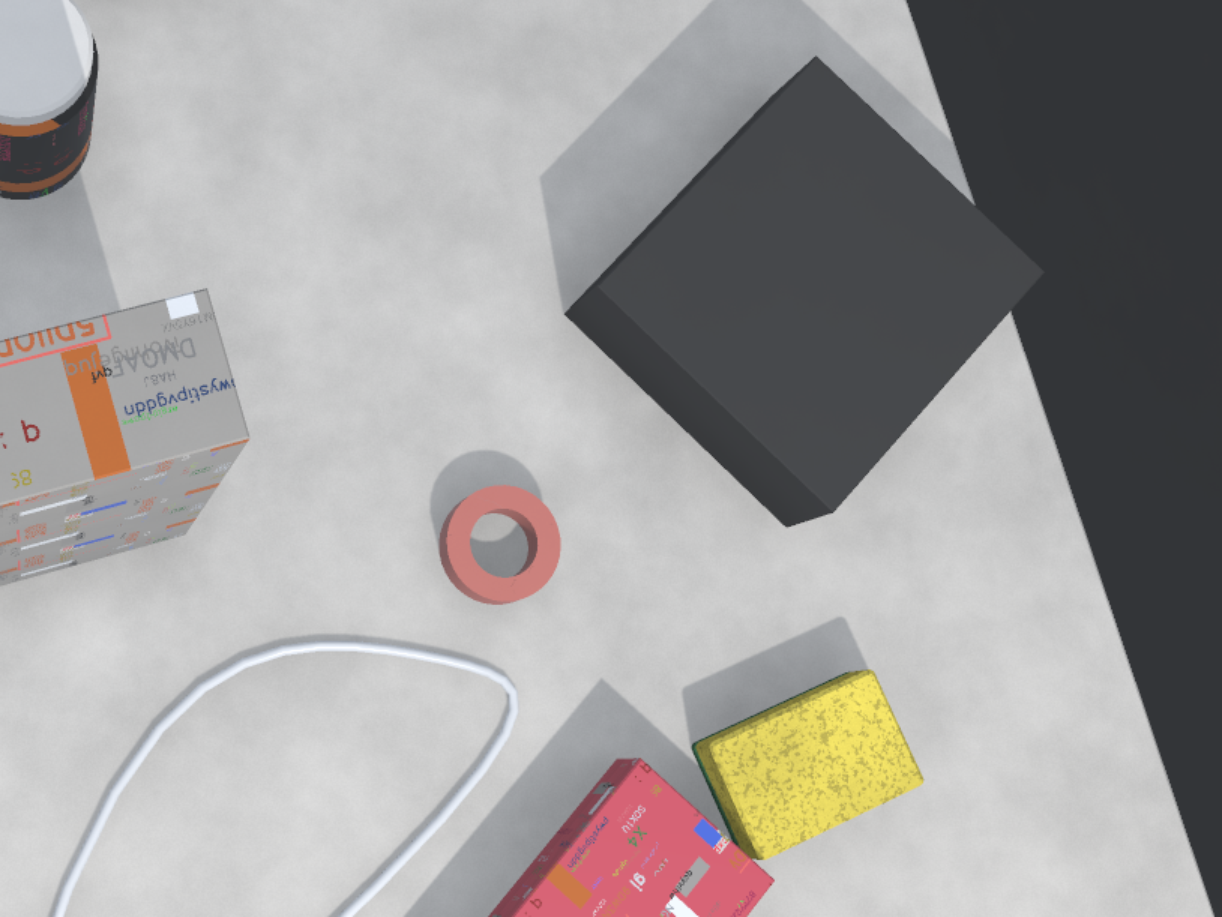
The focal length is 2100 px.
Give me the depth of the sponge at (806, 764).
954 mm
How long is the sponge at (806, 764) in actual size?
92 mm
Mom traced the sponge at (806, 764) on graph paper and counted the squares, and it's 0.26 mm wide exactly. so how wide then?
That 0.26 mm doesn't fit this picture. I'd estimate 59 mm.
